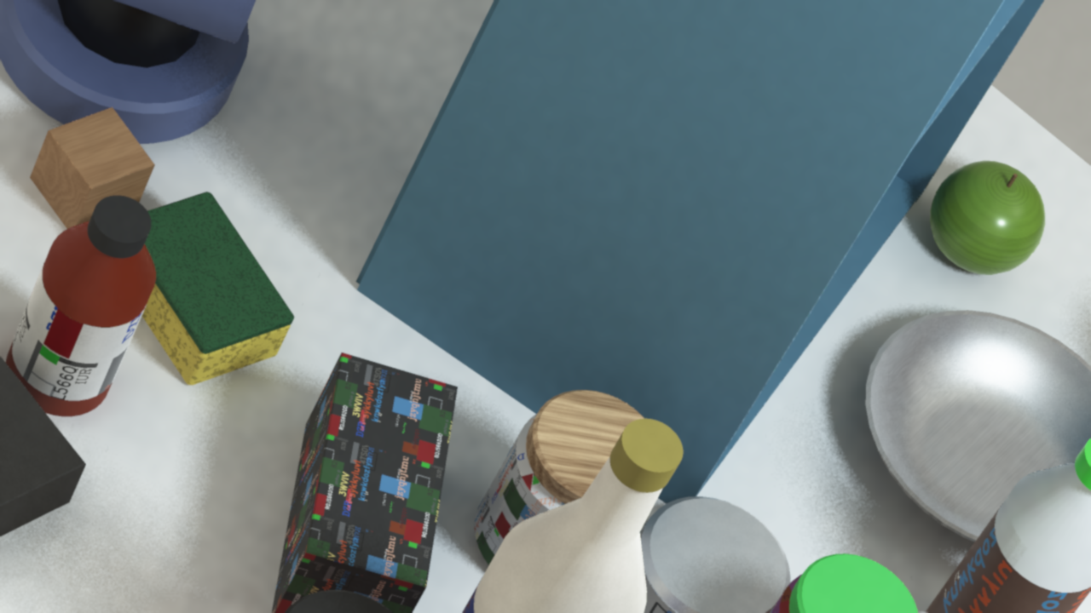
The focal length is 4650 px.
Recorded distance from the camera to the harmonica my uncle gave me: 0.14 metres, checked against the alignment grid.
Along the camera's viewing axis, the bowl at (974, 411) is 2.63 metres out.
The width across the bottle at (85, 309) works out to 0.06 metres.
